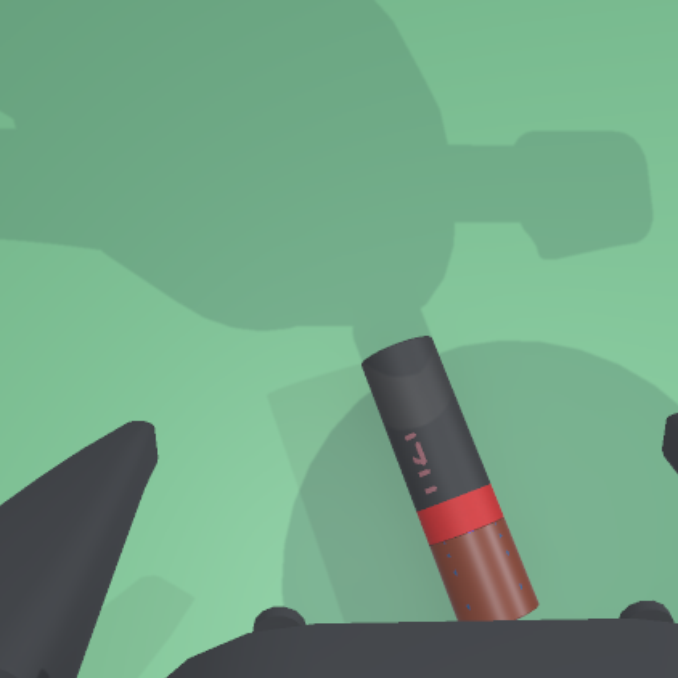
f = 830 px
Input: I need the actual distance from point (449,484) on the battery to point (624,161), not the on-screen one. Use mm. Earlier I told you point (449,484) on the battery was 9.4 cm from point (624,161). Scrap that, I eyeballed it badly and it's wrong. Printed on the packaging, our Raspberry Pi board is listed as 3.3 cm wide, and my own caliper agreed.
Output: 99 millimeters
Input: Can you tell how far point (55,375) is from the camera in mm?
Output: 213 millimeters
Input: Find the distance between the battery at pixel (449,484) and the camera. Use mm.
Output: 184 millimeters
